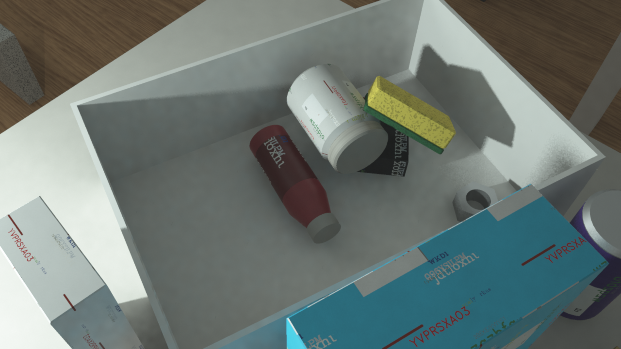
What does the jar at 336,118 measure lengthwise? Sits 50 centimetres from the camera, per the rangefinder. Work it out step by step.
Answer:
Distance from the camera ≈ 50.0 cm (given)
Edges: (302, 72), (370, 164)
Apparent size = √((370 − 302)² + (164 − 72)²) = 114 px
Focal length ≈ 580 px
Physical size = distance from the camera × apparent size / focal length = 50.0 × 114 / 580 = 9.8 cm
